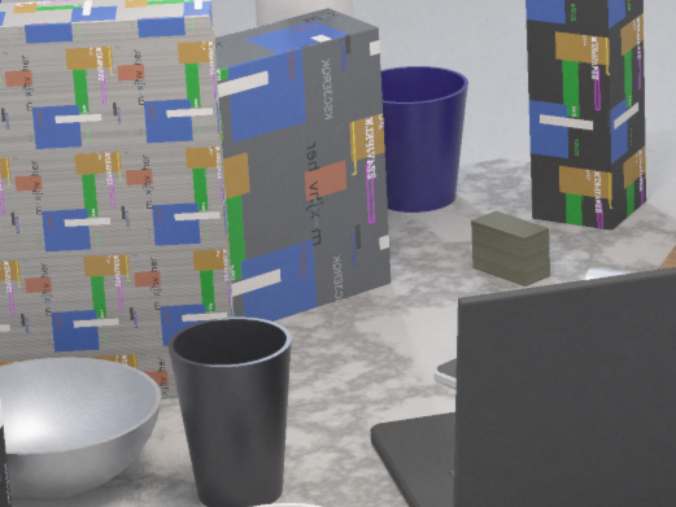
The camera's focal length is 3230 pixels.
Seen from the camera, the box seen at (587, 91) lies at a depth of 2.48 metres.
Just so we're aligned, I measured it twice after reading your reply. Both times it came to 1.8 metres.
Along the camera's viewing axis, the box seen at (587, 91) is 1.8 metres out.
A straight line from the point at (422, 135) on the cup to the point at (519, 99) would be 2.01 metres long.
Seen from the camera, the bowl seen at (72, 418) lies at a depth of 1.6 metres.
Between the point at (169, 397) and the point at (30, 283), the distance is 0.09 metres.
